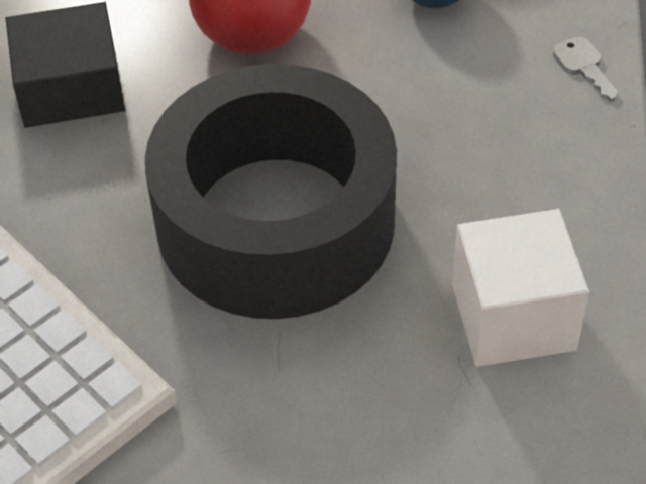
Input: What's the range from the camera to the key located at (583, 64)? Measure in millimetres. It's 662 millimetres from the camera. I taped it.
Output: 662 millimetres
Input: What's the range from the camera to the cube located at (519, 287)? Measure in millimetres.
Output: roughly 540 millimetres
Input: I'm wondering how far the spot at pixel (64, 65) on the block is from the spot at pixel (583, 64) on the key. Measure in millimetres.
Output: roughly 234 millimetres
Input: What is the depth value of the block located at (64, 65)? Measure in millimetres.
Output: roughly 632 millimetres
